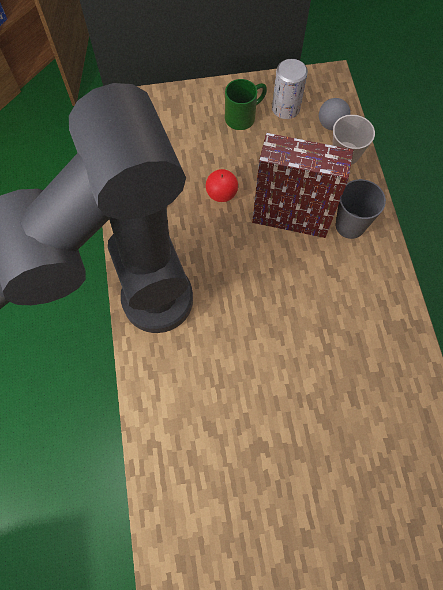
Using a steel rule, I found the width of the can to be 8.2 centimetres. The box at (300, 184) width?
Approximately 20.1 centimetres
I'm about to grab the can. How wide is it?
8.2 centimetres
